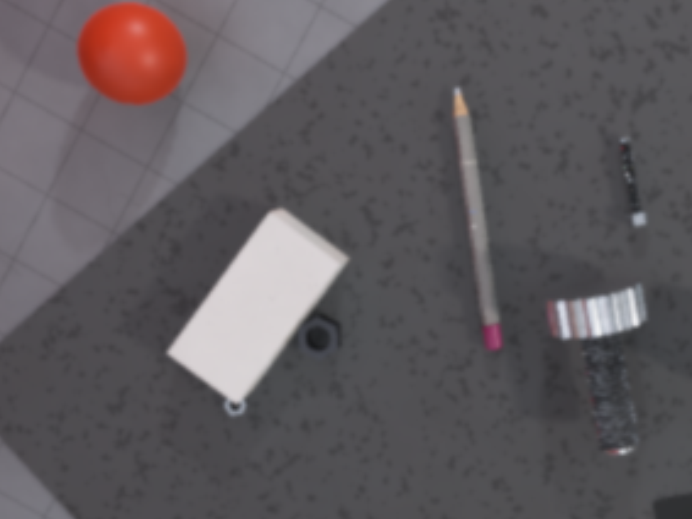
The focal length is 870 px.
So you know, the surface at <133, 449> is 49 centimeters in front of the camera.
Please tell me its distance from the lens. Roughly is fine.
From what you told me, 49 centimeters.

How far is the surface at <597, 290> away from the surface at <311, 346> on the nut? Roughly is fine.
It comes to 15 centimeters.

